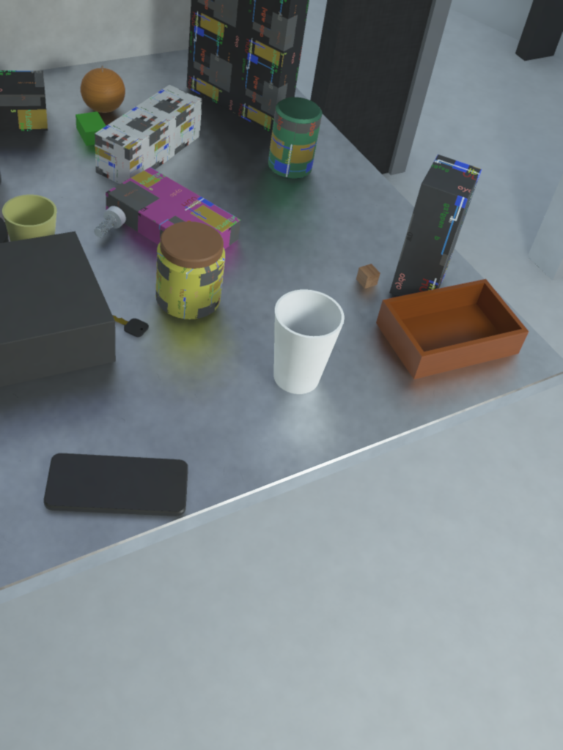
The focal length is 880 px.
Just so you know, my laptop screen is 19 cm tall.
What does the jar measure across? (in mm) roughly 87 mm
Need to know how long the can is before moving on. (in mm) roughly 126 mm
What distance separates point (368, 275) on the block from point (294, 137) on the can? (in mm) roughly 279 mm
